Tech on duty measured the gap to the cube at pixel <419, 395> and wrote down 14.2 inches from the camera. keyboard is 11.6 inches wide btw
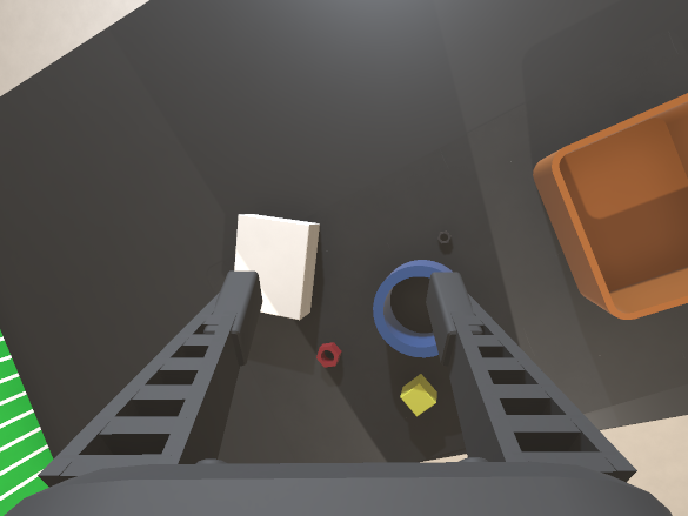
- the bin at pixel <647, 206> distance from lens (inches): 12.2
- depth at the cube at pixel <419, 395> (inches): 14.2
